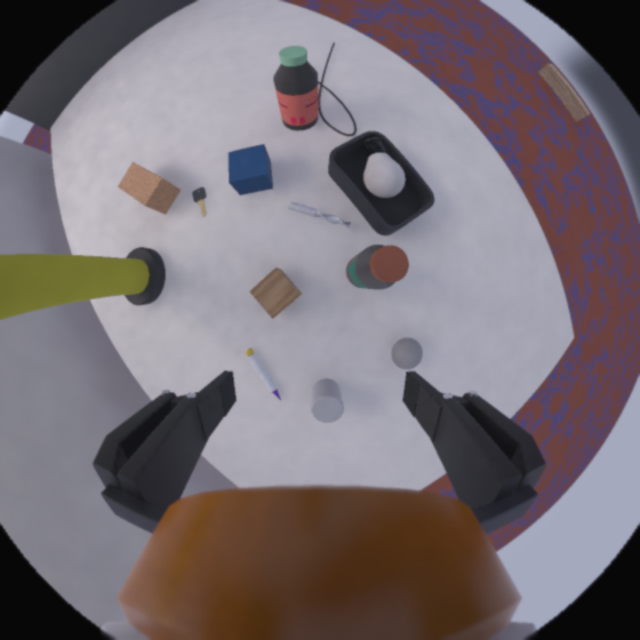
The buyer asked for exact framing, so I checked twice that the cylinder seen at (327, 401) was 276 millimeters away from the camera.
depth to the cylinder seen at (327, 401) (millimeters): 276
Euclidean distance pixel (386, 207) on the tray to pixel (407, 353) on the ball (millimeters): 200
